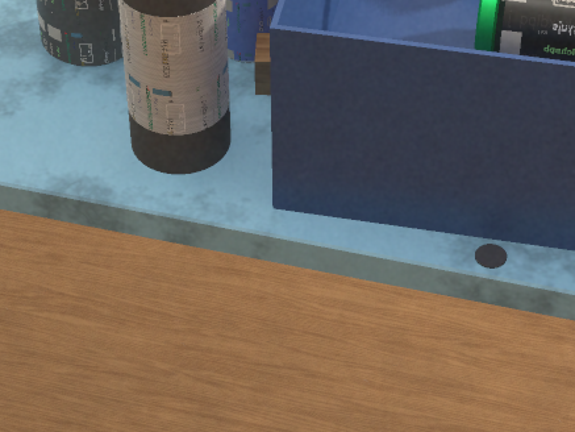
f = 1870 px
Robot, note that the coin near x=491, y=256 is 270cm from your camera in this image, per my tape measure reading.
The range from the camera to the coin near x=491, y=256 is 270cm.
